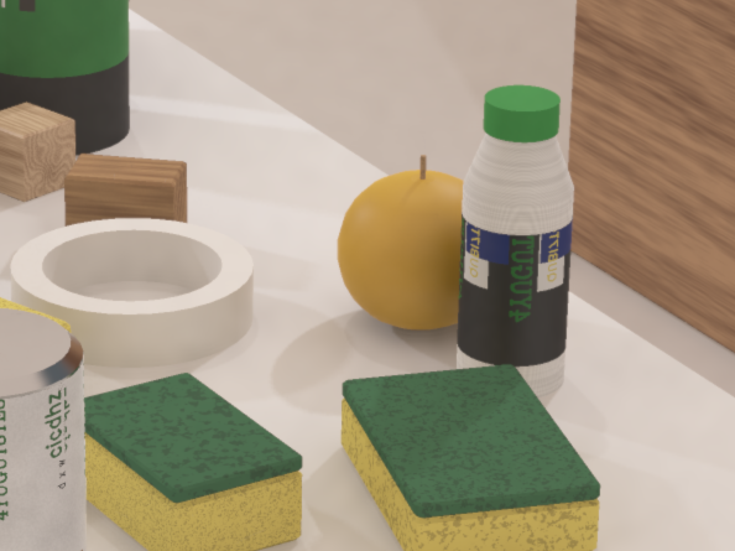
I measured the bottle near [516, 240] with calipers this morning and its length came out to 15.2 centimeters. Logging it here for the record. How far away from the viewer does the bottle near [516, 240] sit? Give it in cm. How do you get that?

Real size ≈ 15.2 cm (your figure)
Edges: (510, 364), (523, 86)
Apparent size = √((523 − 510)² + (364 − 86)²) = 278 px
Focal length ≈ 3310 px
Distance from the camera = focal length × real size ÷ apparent size = 3310 × 15.2 ÷ 278 = 181.0 cm
